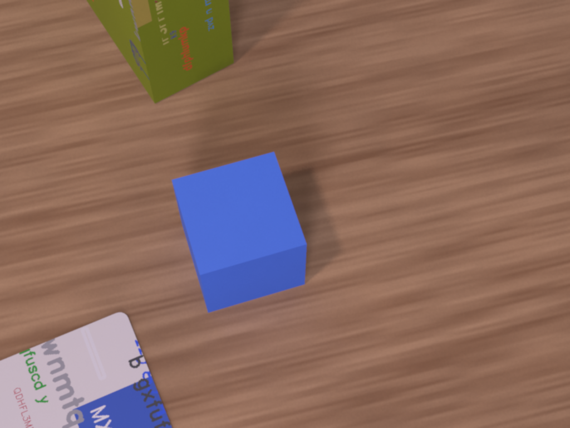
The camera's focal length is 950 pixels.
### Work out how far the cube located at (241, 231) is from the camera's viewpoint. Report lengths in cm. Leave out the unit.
30.3

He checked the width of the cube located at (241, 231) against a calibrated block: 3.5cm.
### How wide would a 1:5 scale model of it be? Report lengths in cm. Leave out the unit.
0.7

